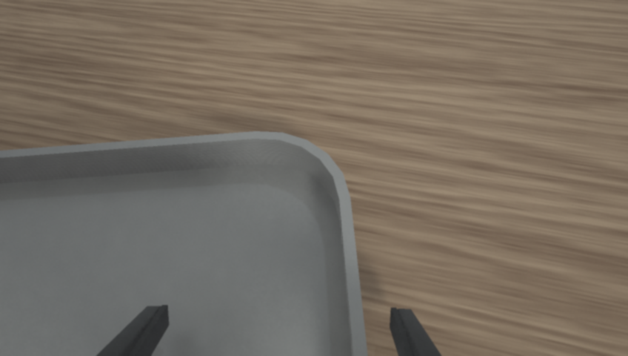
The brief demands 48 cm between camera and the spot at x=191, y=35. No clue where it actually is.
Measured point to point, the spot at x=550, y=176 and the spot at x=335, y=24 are 15.1 cm apart.
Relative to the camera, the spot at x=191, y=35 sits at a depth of 26.5 cm.
